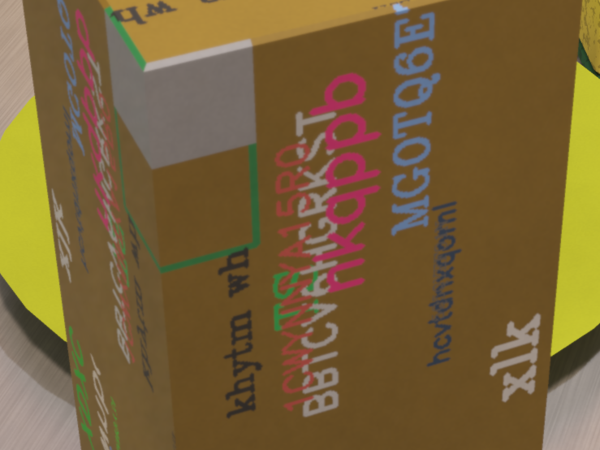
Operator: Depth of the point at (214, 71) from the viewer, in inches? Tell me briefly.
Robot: The camera is 11.1 inches from the point at (214, 71).
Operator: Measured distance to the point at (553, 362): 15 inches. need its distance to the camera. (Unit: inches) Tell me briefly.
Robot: Depth: 15 inches.
